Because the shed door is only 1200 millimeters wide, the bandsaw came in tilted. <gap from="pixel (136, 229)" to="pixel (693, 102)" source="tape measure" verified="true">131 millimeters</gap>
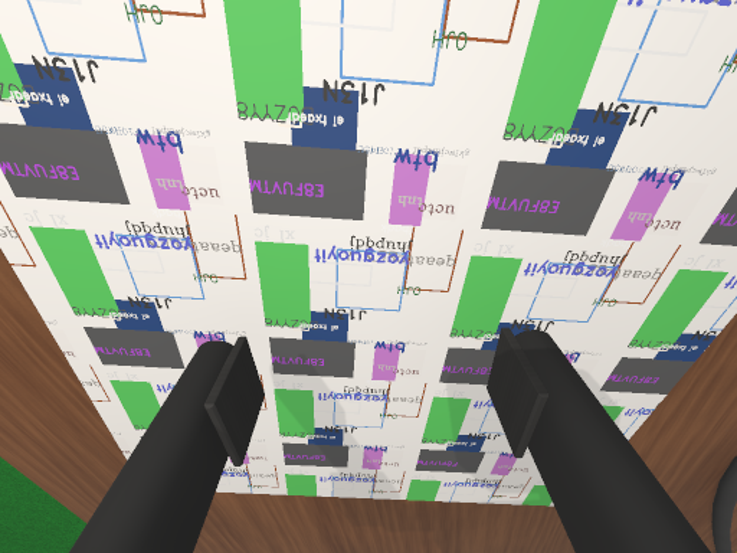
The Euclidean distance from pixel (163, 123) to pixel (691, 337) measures 158 millimeters.
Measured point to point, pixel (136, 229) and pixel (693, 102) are 131 millimeters apart.
